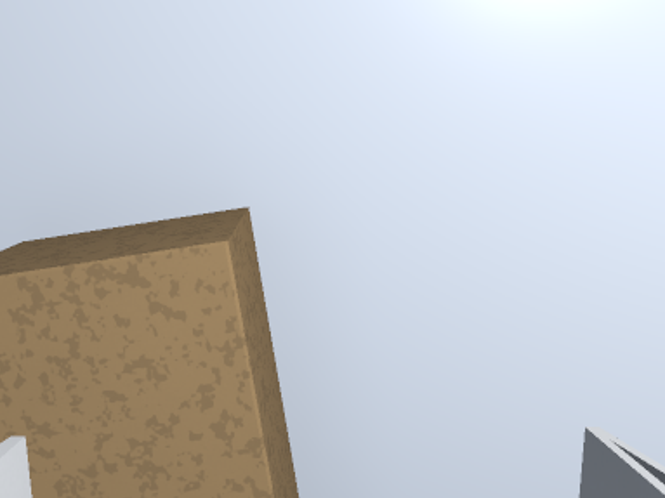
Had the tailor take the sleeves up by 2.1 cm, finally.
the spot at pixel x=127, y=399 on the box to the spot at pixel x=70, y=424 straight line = 1.6 cm.
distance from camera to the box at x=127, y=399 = 16 cm.
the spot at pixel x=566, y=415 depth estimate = 23.6 cm.
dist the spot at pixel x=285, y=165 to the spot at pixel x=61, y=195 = 7.4 cm.
